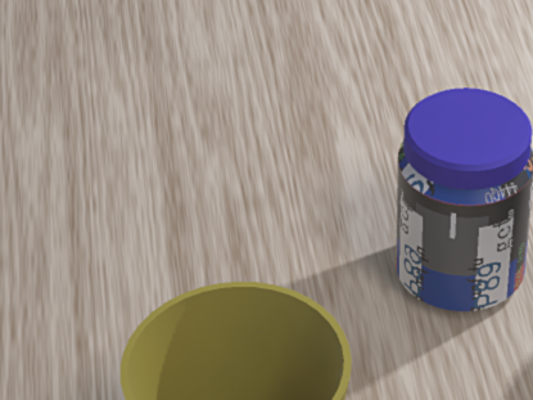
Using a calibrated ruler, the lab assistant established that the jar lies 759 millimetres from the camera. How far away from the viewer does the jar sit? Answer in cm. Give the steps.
Distance ~ 75.9 cm (as stated)
There's nothing to calculate: the depth is 75.9 cm.
